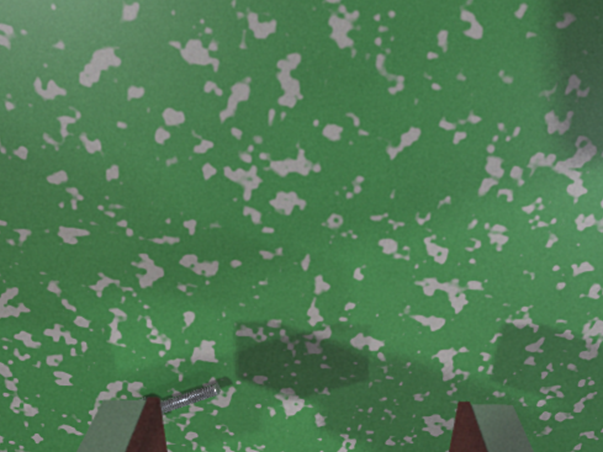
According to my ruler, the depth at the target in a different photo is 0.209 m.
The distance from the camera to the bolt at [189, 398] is 0.125 m.
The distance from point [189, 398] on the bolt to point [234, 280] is 0.033 m.
